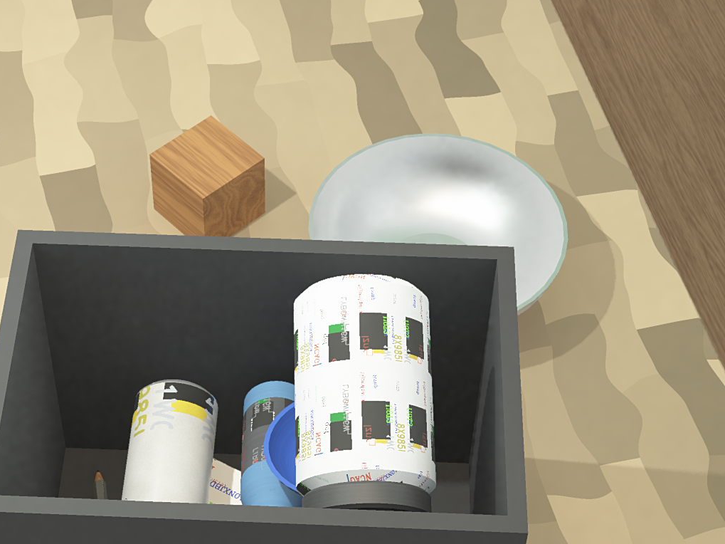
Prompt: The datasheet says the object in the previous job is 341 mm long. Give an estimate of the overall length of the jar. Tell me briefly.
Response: The span of the jar along its longest direction is 134 mm.

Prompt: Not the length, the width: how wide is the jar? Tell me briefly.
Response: Measured across, the jar comes to 77 mm.

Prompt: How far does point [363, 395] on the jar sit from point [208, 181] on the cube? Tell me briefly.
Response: The distance from point [208, 181] on the cube to point [363, 395] on the jar is 379 mm.

